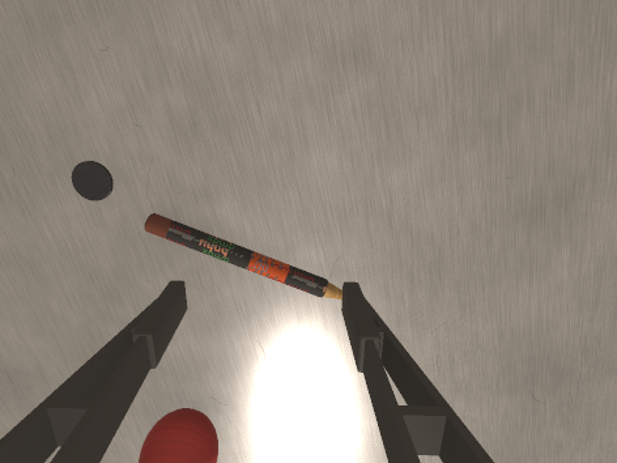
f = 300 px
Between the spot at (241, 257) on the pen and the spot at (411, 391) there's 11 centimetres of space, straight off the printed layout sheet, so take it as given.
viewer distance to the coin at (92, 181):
17 centimetres.
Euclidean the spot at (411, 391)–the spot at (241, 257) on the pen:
11 centimetres.
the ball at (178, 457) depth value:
20 centimetres.
